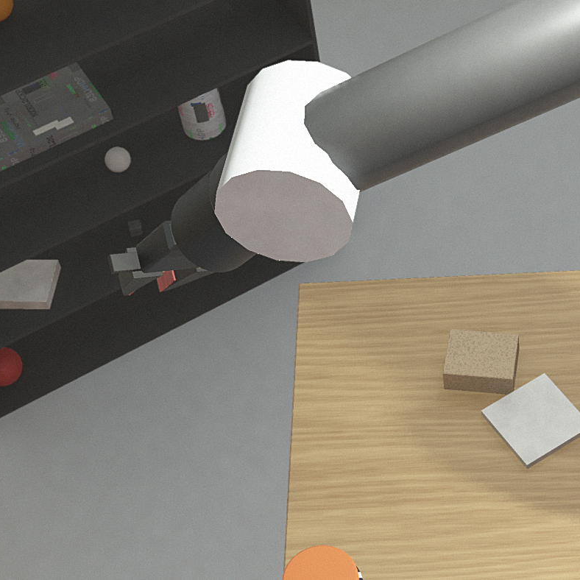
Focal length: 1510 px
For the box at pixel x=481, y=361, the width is 0.08 m.
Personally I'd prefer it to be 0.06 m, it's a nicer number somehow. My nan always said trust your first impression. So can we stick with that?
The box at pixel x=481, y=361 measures 0.08 m across.
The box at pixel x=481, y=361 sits 1.68 m from the camera.
